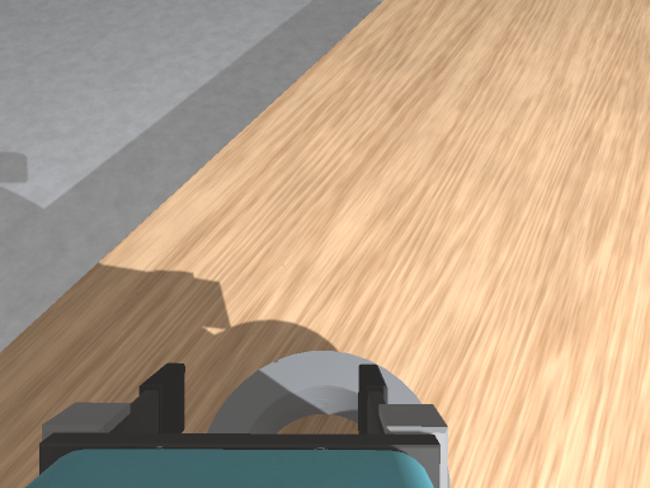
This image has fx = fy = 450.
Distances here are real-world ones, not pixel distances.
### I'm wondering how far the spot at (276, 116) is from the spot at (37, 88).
214 centimetres

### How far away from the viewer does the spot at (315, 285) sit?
31 centimetres

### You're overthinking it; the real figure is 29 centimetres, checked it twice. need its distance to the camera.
29 centimetres

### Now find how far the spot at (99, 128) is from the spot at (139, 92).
26 centimetres

